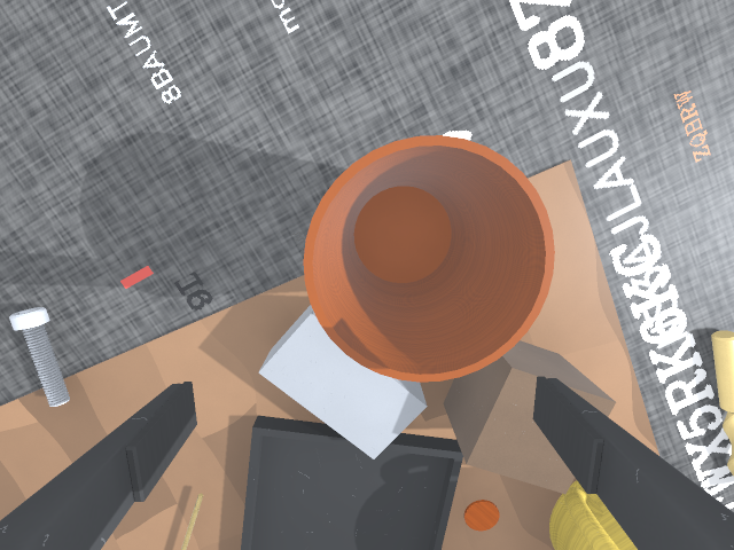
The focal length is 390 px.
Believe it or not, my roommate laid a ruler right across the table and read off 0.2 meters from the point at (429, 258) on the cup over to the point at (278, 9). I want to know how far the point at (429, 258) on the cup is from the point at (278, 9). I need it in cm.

20

